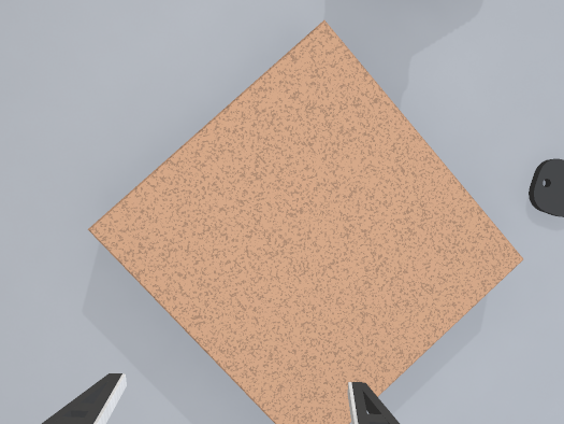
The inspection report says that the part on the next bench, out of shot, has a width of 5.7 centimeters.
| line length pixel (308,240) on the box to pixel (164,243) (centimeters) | 5.6 |
